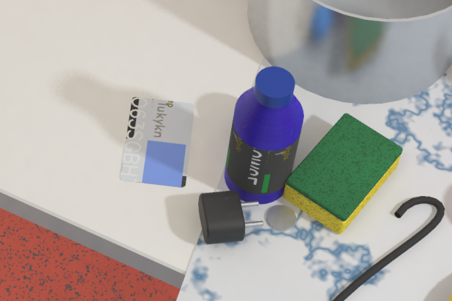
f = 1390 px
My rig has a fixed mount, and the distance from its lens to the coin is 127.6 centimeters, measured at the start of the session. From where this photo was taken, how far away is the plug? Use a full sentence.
The plug has a depth from the camera of 124.1 centimeters.
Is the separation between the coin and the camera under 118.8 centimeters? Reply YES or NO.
NO
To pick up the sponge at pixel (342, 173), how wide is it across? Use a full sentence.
For the sponge at pixel (342, 173), the width is 7 centimeters.
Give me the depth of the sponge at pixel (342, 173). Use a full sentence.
Along the camera's viewing axis, the sponge at pixel (342, 173) is 127.7 centimeters out.
